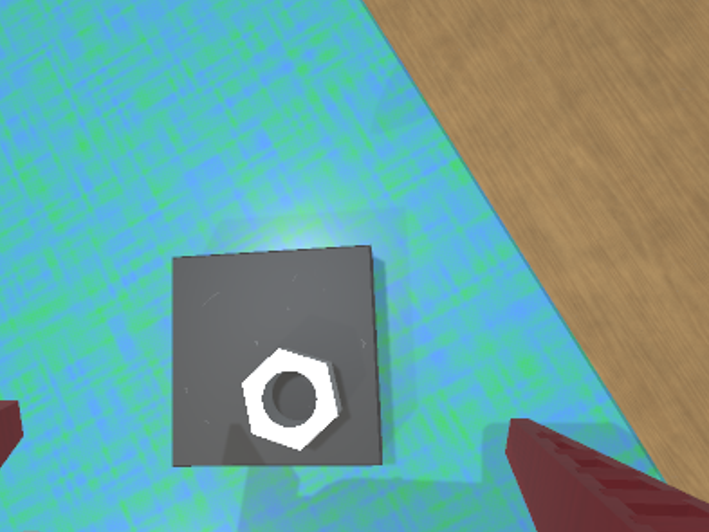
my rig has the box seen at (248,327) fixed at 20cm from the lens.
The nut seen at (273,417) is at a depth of 18.2cm.
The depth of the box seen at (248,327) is 20cm.
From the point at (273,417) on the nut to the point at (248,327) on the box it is 3.8cm.
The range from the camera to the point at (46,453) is 22.4cm.
